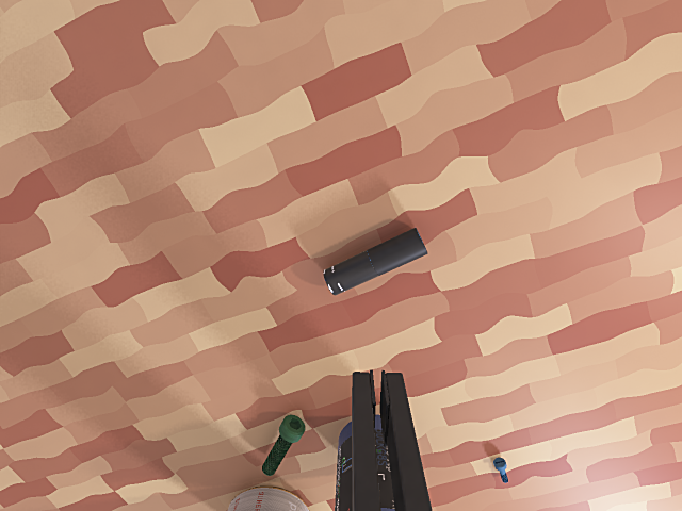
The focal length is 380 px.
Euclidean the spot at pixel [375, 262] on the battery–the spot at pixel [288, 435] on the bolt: 0.152 metres
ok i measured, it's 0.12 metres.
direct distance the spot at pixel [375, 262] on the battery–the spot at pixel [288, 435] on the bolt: 0.12 metres
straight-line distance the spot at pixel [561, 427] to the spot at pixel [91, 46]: 0.32 metres
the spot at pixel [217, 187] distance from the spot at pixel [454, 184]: 0.115 metres
